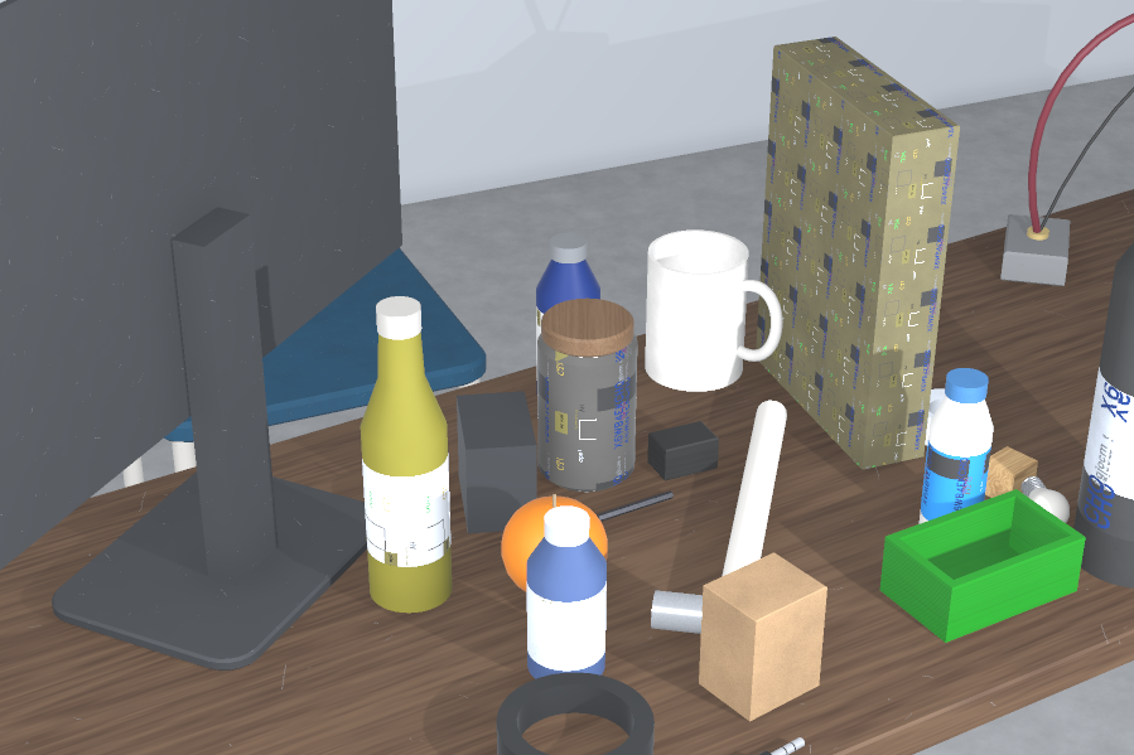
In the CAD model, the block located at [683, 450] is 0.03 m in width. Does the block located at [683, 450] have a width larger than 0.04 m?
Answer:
Nope
